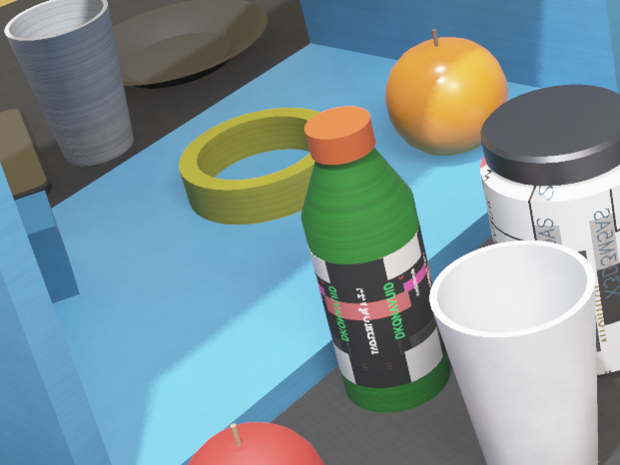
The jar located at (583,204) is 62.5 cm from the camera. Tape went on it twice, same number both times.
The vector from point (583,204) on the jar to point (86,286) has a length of 31.7 cm.
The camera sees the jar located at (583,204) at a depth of 62.5 cm.
